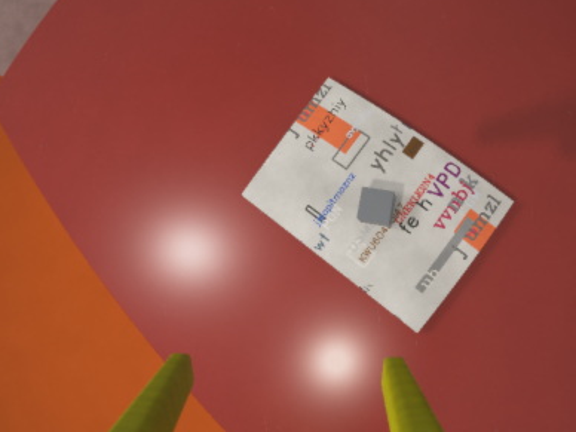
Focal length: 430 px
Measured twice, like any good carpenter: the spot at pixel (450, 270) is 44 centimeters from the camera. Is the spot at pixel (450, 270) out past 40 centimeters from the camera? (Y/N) Y
